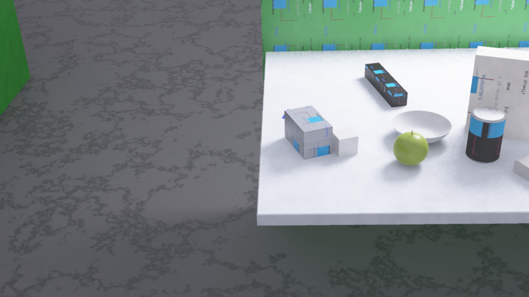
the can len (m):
0.13
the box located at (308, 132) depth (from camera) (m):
1.51
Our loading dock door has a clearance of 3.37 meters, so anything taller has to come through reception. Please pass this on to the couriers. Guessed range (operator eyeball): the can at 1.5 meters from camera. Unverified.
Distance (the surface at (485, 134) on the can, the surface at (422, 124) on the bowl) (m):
0.21
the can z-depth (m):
1.46
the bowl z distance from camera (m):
1.65
